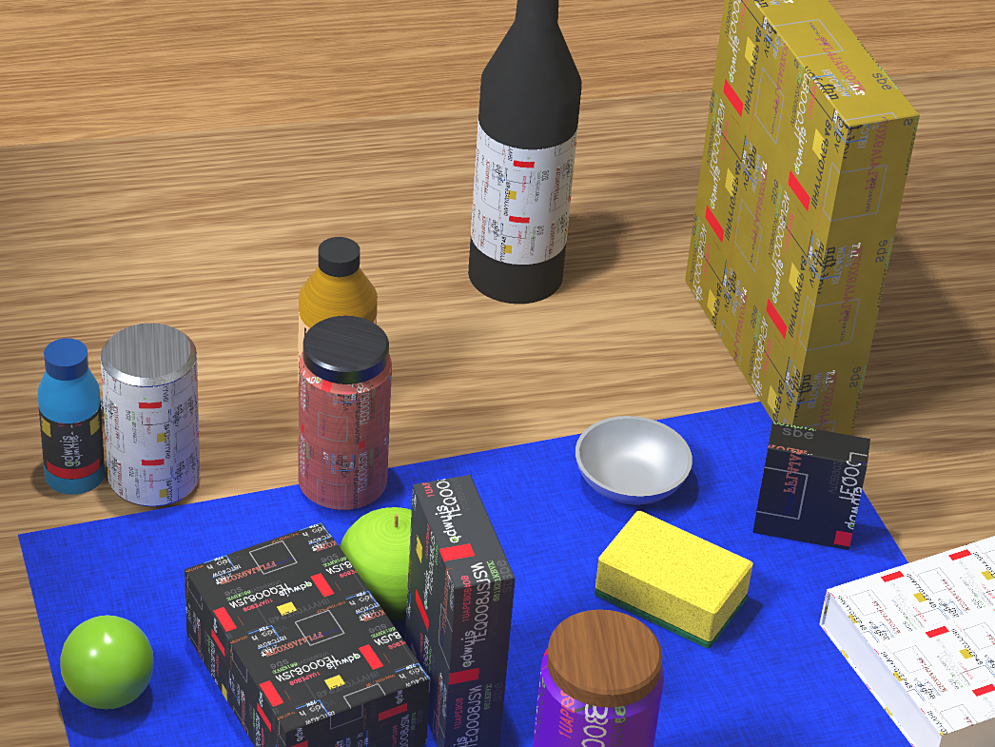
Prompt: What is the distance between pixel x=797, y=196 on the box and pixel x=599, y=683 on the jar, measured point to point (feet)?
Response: approx. 1.5 feet

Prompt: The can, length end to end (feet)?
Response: approx. 0.4 feet

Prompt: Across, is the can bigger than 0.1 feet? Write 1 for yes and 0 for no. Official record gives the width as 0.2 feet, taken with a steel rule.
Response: 1

